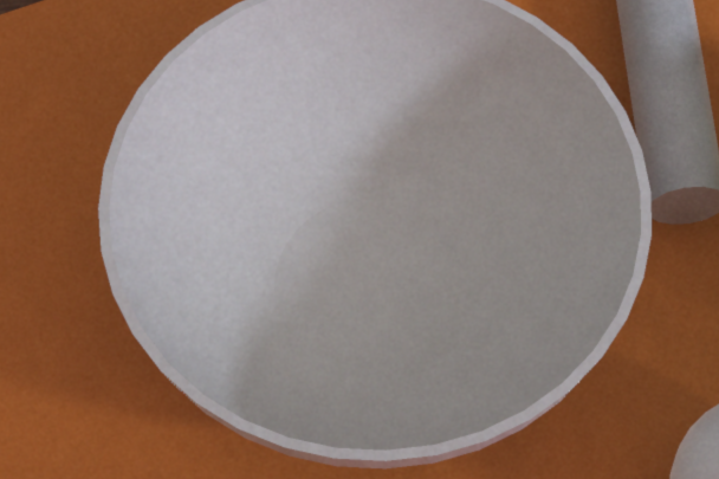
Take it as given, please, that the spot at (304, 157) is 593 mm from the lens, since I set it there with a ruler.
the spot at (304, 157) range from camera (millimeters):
593
